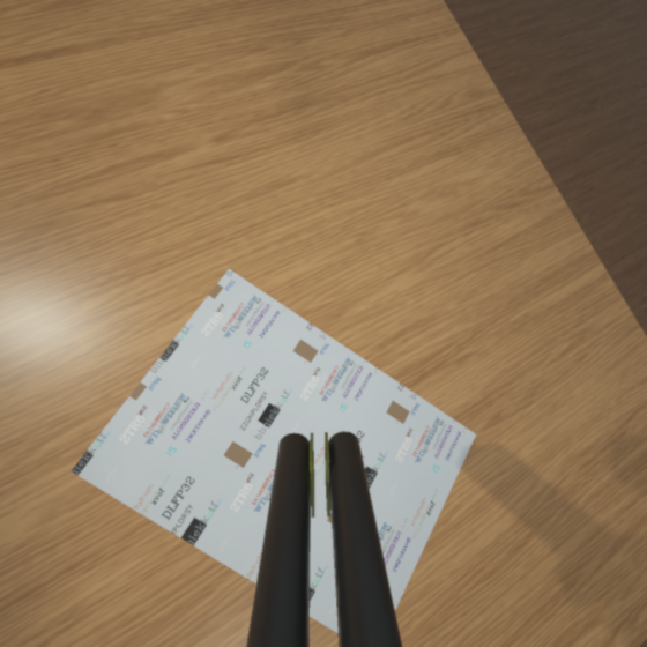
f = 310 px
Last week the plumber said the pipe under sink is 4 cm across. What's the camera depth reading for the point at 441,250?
about 34 cm
